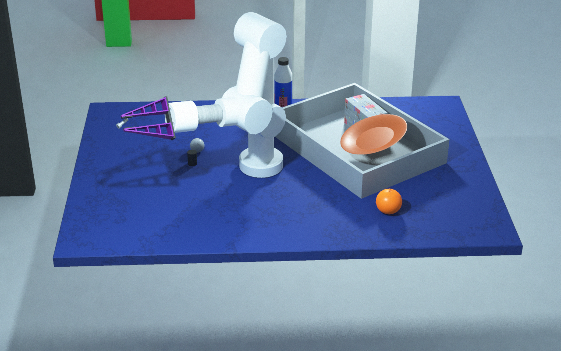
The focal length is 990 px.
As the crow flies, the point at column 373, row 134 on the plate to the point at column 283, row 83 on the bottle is 0.35 m.
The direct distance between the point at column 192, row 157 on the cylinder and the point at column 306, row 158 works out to 0.31 m.
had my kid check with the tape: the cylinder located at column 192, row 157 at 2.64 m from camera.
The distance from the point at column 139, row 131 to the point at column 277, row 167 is 0.47 m.
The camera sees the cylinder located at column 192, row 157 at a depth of 2.64 m.
